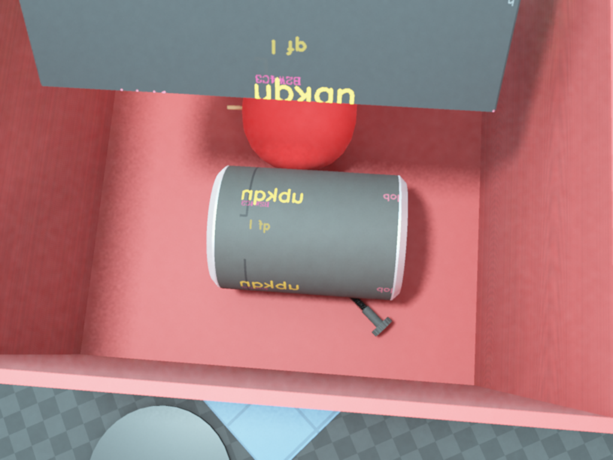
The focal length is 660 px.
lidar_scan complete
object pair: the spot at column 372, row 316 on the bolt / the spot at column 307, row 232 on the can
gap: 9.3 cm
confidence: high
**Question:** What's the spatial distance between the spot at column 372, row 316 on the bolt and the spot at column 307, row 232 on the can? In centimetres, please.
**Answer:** 9.3 cm.

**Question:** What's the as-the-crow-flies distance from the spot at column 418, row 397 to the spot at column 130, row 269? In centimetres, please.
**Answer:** Roughly 28.6 cm.

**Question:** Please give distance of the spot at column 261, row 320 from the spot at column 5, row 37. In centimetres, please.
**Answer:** Roughly 24 cm.

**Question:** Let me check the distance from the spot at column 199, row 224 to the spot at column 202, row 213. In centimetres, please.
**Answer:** Roughly 0.8 cm.

